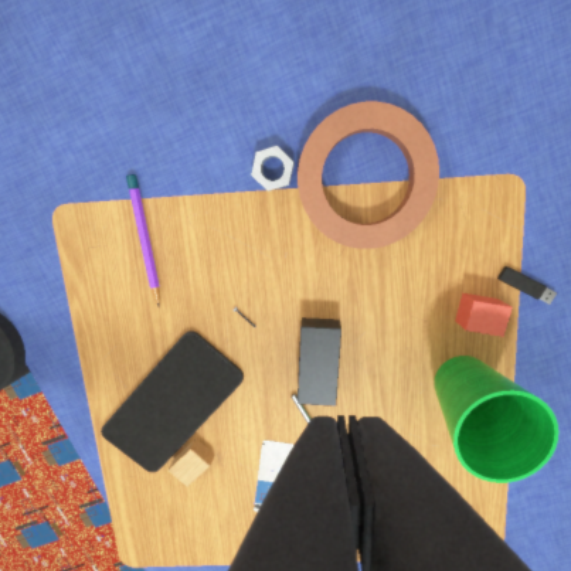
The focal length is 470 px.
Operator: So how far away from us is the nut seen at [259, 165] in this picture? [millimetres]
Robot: Around 400 mm.
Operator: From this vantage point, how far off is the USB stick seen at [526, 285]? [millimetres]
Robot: Around 412 mm.
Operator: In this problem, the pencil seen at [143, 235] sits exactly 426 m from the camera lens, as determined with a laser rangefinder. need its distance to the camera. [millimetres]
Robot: Roughly 426 mm. The 426 m figure must have the wrong number or unit.
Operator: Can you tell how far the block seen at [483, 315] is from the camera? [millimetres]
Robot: Around 394 mm.
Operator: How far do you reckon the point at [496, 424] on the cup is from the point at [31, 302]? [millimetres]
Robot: Around 446 mm.
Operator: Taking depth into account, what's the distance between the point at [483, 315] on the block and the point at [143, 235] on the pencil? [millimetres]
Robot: Around 306 mm.
